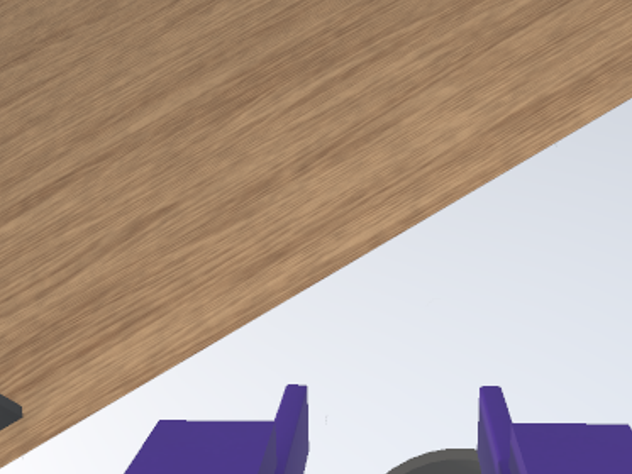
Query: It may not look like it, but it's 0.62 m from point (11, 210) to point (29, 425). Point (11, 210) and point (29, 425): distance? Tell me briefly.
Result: 0.62 m
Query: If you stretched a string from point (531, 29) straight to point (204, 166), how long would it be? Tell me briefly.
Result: Straight line: 0.774 m.
